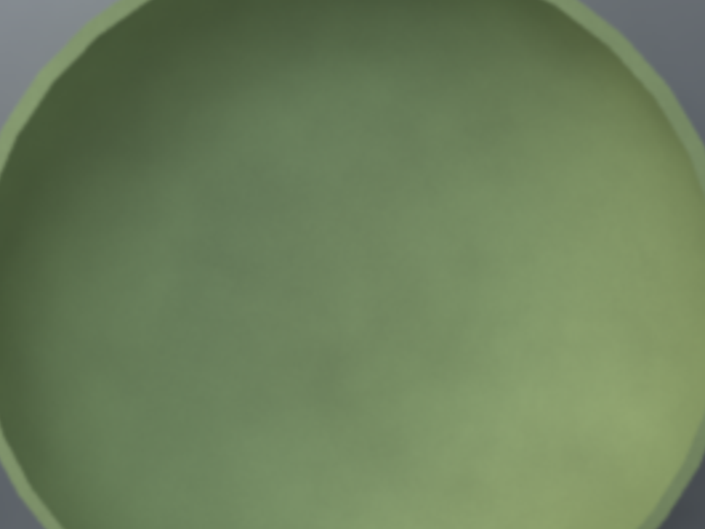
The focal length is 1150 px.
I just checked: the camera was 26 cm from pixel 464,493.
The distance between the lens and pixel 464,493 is 26 cm.
